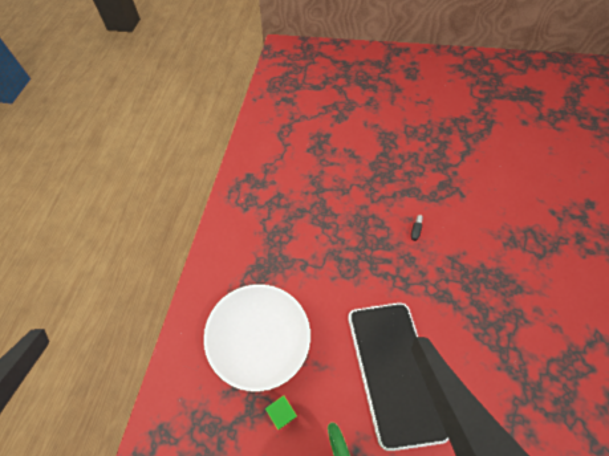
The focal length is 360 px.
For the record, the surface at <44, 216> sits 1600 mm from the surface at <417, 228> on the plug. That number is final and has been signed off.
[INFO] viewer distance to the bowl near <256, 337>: 510 mm.
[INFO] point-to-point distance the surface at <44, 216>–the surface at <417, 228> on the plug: 1600 mm.
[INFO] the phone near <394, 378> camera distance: 482 mm.
